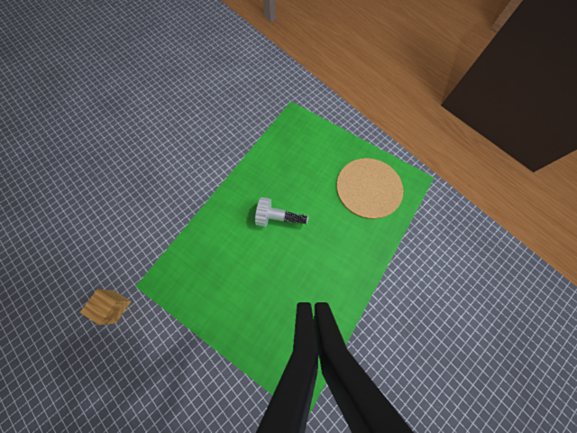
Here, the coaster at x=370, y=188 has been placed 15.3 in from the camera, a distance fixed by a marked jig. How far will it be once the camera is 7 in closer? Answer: It works out to 8.3 in.
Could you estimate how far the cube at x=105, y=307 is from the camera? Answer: Depth: 12 in.
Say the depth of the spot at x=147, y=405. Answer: That's 11.7 in.
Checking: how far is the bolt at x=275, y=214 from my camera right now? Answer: The camera is 13.7 in from the bolt at x=275, y=214.
